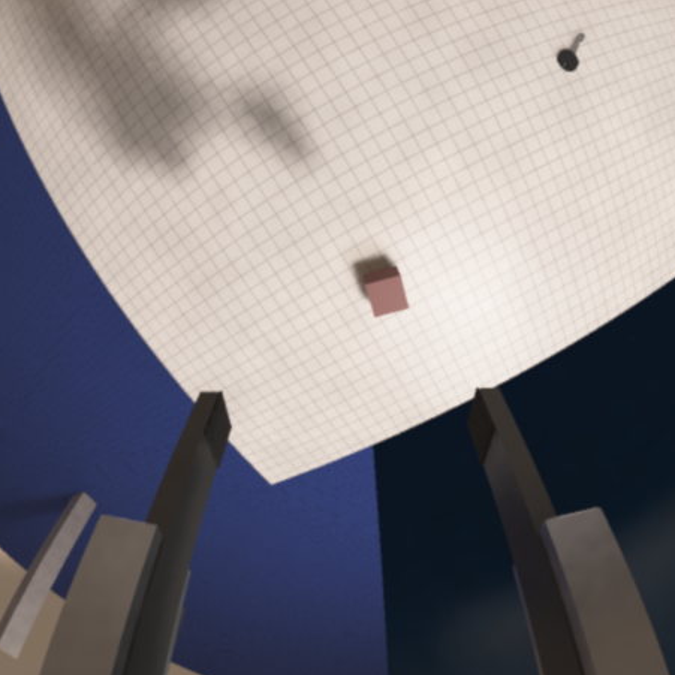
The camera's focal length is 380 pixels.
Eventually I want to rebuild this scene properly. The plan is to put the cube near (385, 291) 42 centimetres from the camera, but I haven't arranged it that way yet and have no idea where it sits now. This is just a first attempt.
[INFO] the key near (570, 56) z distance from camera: 23.6 centimetres
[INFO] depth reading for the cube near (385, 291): 31.8 centimetres
